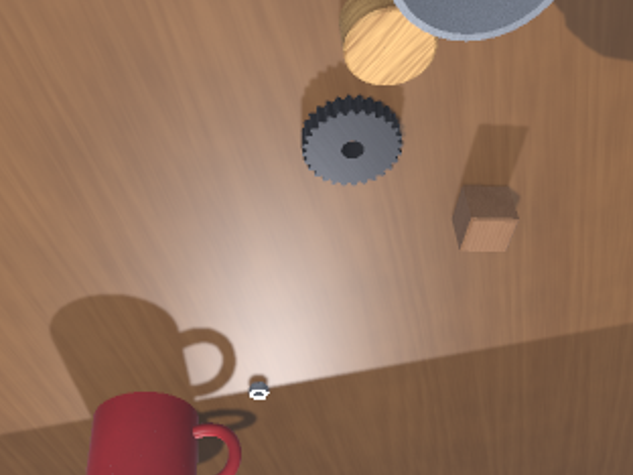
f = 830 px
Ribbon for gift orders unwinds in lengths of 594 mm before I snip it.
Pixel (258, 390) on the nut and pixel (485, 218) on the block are 246 mm apart.
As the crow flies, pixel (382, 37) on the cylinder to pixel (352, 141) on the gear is 76 mm.
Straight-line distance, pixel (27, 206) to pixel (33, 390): 197 mm.
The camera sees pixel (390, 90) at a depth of 440 mm.
